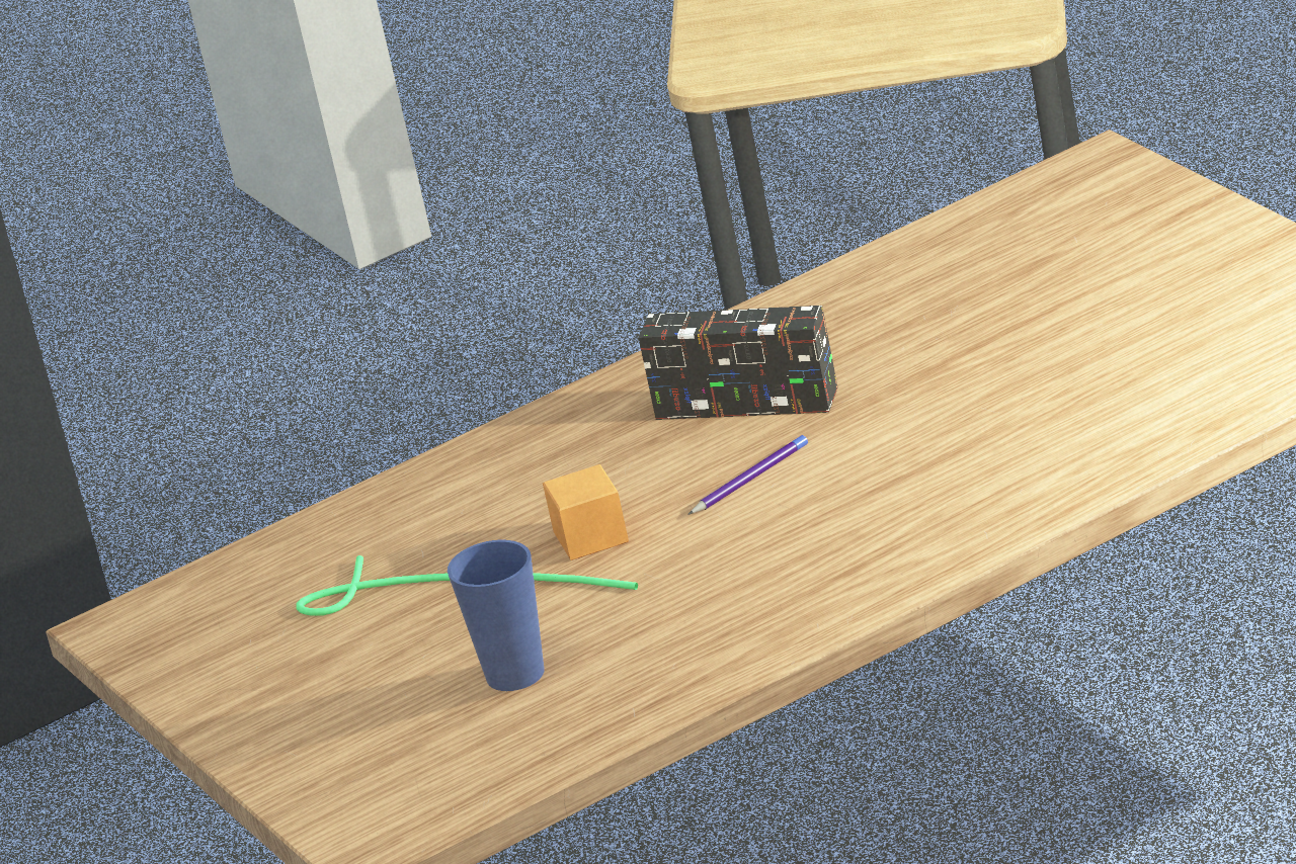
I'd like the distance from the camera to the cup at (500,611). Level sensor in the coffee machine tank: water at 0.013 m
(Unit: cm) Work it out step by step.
Real span ≈ 5.9 cm
Edge pixels: (465, 619), (537, 611)
Span in pixels = √((537 - 465)² + (619 - 611)²) = 72 px
Focal length ≈ 4910 px
Distance from the camera = focal length × real span / span in pixels = 4910 × 5.9 / 72 = 402.3 cm
